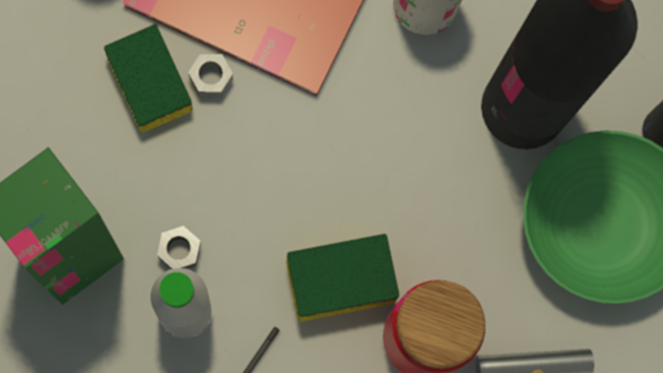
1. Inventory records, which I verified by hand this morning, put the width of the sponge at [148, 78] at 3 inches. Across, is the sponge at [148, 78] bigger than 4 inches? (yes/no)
no
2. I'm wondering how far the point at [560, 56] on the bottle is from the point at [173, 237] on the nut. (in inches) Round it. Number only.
21
